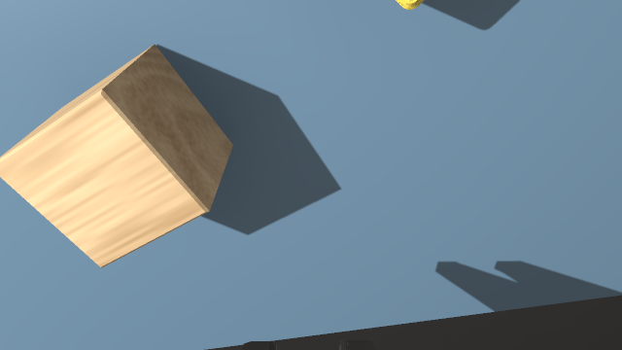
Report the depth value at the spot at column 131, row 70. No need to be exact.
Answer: I'd say 14 centimetres.
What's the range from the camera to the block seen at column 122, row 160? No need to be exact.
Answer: 13 centimetres.
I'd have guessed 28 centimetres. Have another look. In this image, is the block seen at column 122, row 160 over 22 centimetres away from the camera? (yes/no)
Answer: no
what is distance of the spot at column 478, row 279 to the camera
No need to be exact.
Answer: 21 centimetres from the camera.
